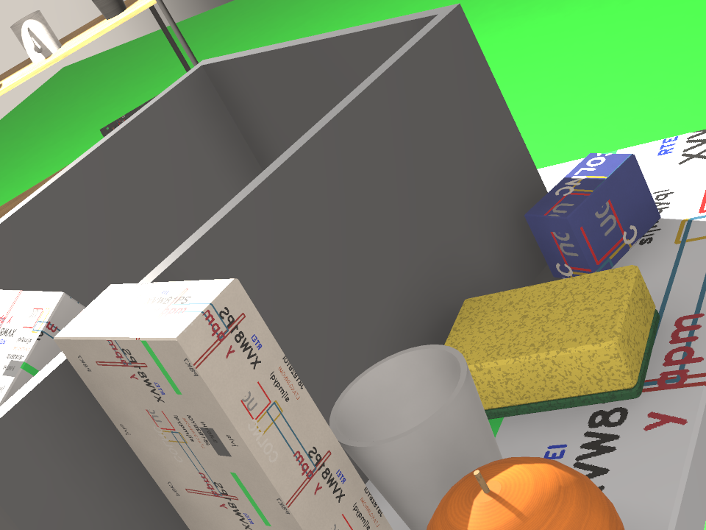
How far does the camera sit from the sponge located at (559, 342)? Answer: 0.597 metres
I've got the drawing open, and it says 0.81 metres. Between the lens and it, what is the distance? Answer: 0.81 metres
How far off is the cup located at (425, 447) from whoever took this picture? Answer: 0.682 metres
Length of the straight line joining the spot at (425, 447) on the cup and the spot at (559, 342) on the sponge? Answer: 0.17 metres
